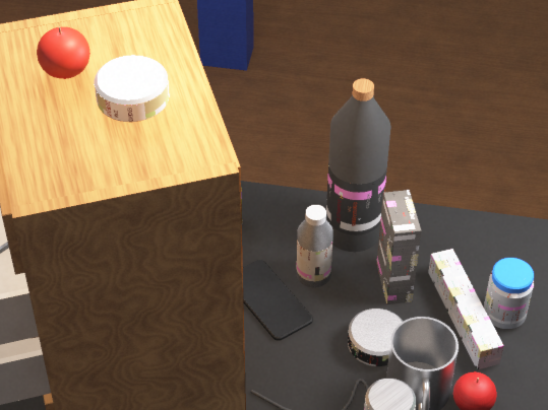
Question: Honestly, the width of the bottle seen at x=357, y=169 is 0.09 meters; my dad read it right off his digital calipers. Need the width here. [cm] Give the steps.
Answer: Physical span = 9.0 cm, as given
Answer: 9.0 cm
